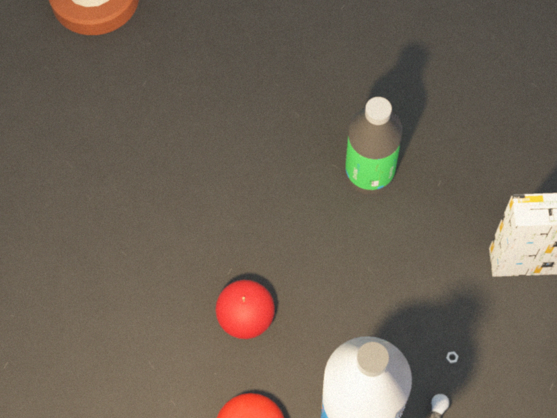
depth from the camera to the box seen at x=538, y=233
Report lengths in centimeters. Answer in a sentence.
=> The camera is 129.3 cm from the box seen at x=538, y=233.
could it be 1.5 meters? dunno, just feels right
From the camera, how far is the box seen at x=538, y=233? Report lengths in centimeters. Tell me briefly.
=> Depth: 129.3 cm.
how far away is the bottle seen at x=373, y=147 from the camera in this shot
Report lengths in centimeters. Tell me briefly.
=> Somewhere near 135.5 cm.
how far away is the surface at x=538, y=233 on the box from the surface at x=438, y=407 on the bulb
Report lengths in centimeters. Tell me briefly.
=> Somewhere around 23.8 cm.
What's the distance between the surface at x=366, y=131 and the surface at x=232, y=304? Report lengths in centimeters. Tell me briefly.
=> Close to 26 cm.
